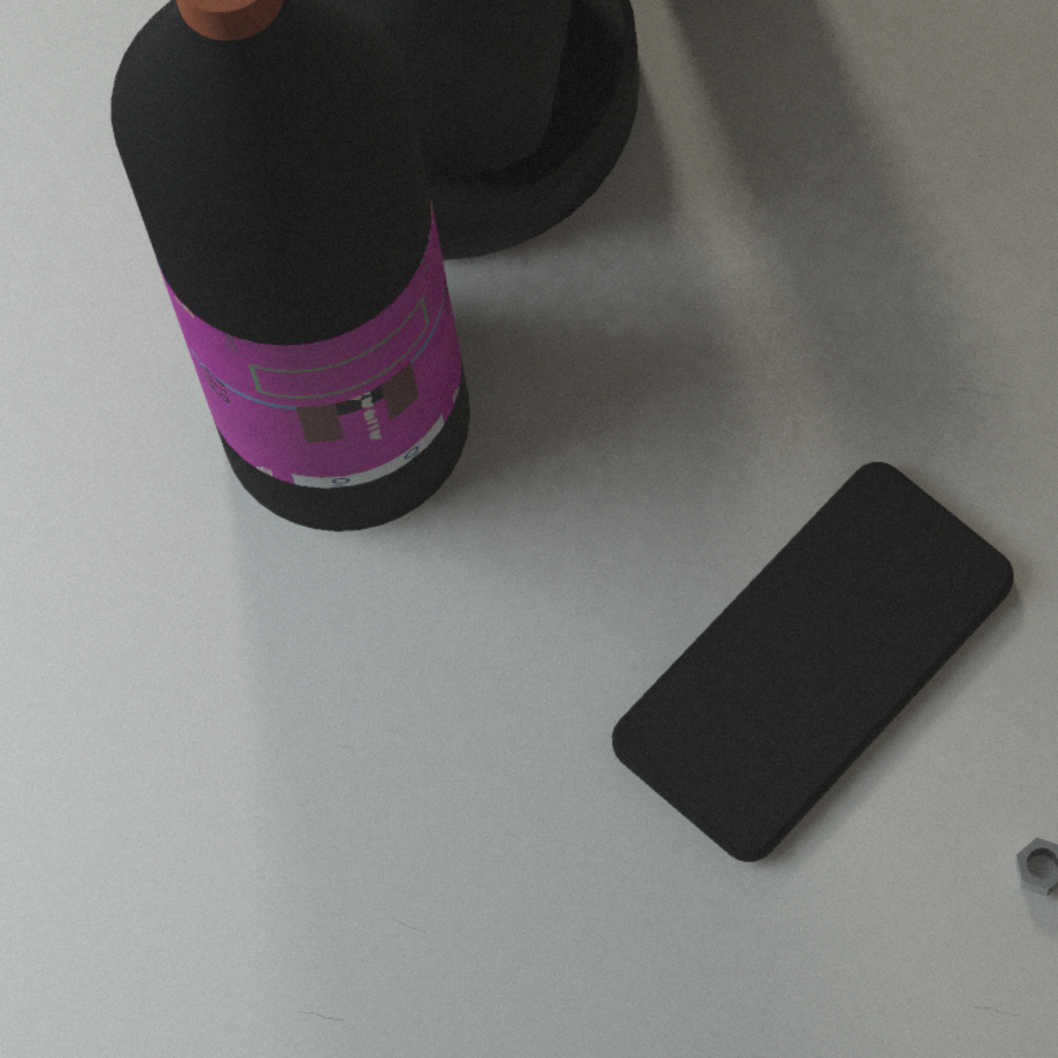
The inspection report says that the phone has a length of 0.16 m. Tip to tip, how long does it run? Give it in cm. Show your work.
Actual size ≈ 16.0 cm (your figure)
There's nothing to calculate: the length is 16.0 cm.
